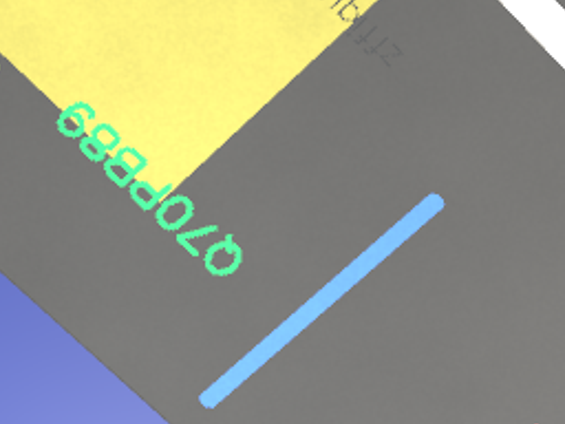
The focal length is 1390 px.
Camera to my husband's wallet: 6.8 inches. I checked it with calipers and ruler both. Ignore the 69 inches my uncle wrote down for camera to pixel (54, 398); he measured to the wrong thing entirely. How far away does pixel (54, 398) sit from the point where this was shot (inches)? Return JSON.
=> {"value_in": 10.8}
